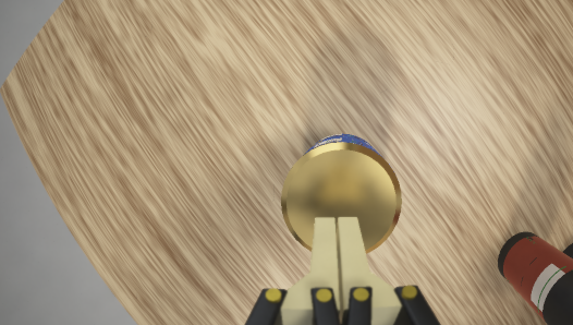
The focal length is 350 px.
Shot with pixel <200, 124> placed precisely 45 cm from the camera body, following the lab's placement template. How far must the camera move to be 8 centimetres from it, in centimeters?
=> 37
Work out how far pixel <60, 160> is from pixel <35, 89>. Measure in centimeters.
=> 13.5
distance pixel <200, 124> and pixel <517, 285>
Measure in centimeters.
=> 44.8
